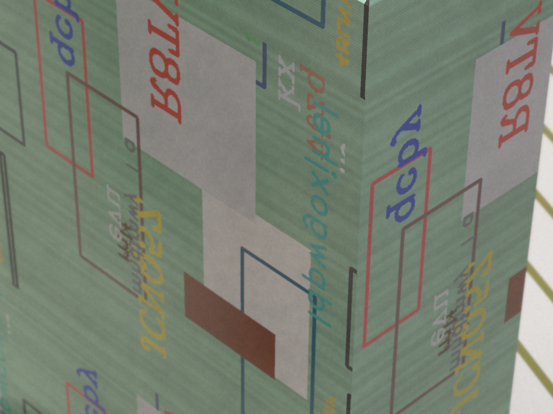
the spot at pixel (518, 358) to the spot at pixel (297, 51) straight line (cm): 22
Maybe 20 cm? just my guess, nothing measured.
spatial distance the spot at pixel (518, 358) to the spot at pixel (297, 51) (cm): 22
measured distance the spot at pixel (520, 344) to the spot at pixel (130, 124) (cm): 19
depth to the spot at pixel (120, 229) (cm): 44
